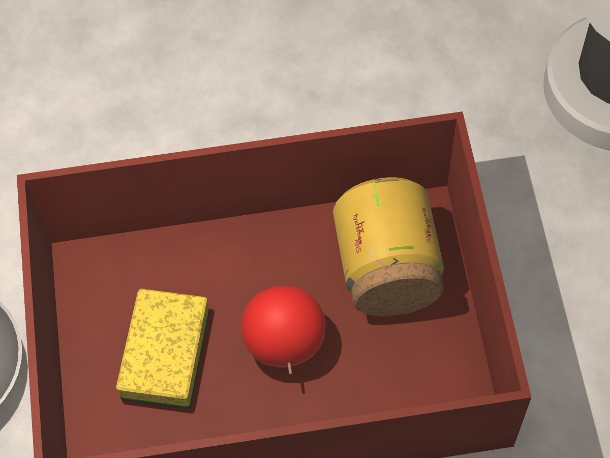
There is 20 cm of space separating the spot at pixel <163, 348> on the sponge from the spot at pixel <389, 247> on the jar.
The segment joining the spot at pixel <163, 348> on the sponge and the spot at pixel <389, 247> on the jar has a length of 20 cm.
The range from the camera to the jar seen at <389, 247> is 107 cm.
